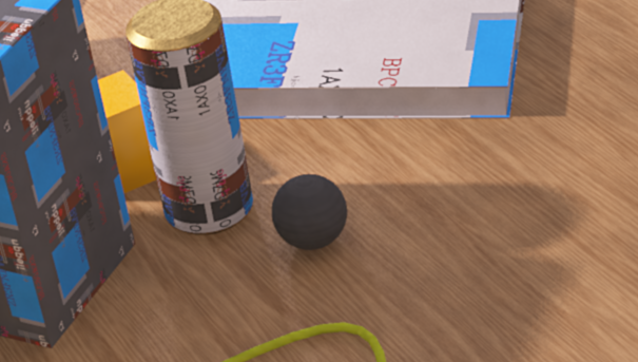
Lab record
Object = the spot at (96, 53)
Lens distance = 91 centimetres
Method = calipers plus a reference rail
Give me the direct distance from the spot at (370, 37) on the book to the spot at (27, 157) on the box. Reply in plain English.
It comes to 23.1 centimetres.
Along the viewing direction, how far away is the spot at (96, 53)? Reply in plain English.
From what you told me, 91 centimetres.
